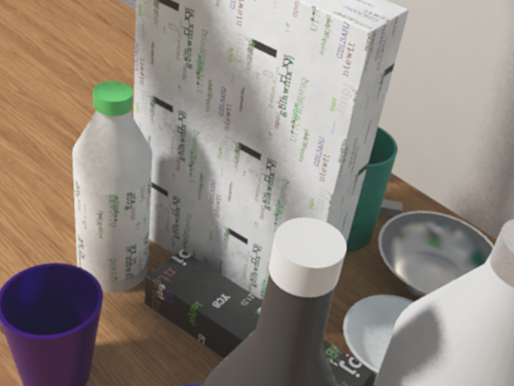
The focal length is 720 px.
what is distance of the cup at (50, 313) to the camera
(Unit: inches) 22.4 inches.
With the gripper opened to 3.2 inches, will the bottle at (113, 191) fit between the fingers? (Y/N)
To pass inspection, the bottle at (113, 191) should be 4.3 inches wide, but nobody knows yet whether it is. Y.
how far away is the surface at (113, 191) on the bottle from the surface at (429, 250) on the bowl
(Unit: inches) 13.5 inches.
